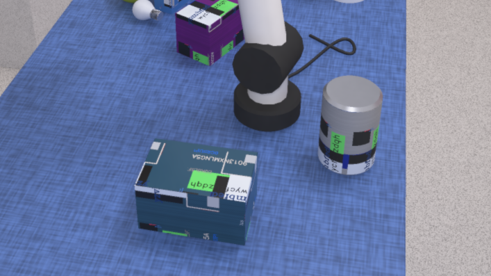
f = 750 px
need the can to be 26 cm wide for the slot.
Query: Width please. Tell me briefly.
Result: 7.1 cm or so.
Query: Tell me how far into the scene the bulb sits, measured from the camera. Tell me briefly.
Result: About 127.1 cm from the camera.
